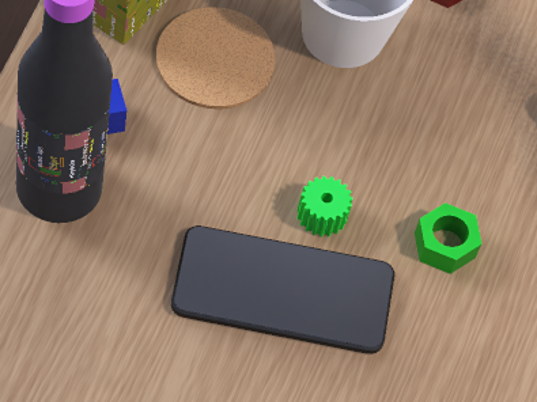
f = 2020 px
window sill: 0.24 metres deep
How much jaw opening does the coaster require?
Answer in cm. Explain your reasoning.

Distance ~ 144.4 cm
Edge pixels: (157, 57), (273, 57)
Size in the image = 273 - 157 = 116 px
True size = distance * size in the image / focal length = 144.4 * 116 / 2020 = 8.3 cm
